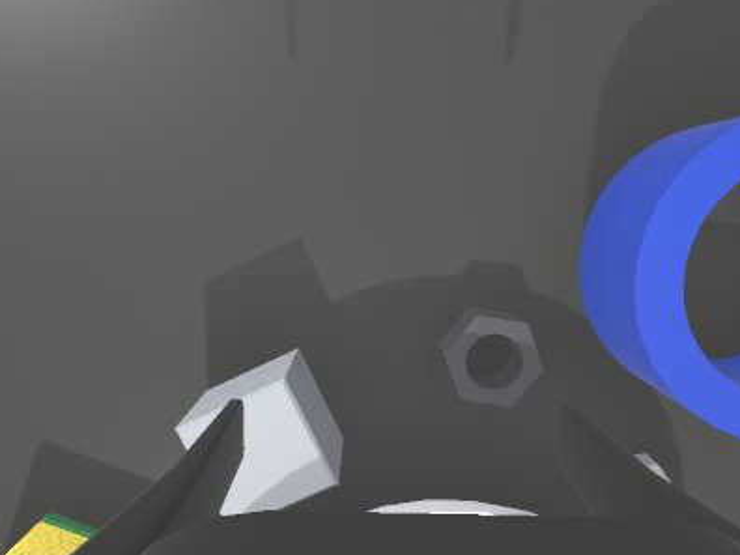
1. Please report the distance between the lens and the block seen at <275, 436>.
19.4 centimeters
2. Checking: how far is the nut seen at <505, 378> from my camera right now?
22.4 centimeters
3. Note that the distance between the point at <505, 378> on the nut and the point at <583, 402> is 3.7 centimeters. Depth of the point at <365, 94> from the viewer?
21.6 centimeters
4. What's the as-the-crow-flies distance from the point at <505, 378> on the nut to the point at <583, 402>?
3.7 centimeters
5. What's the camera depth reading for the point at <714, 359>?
23 centimeters
